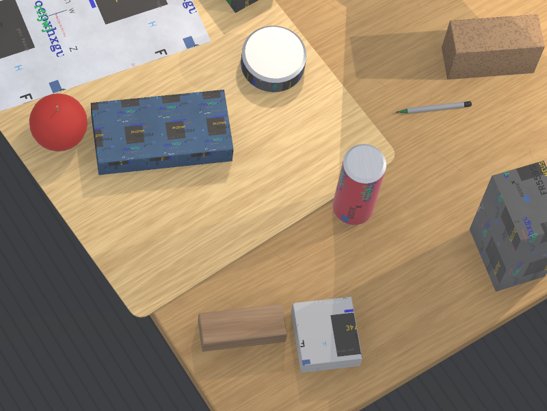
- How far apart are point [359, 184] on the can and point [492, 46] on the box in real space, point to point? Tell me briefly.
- Estimated: 0.3 m.
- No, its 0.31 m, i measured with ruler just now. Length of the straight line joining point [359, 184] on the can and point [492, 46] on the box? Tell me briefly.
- 0.31 m
